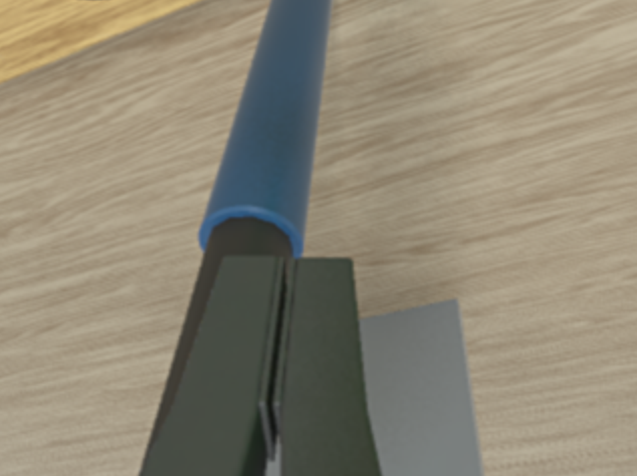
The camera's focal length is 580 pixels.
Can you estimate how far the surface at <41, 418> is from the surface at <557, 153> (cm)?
202.1 centimetres.

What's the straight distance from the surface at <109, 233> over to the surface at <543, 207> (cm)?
106 centimetres.

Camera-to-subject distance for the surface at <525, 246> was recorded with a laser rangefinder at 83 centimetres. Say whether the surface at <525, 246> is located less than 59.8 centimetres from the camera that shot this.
No.

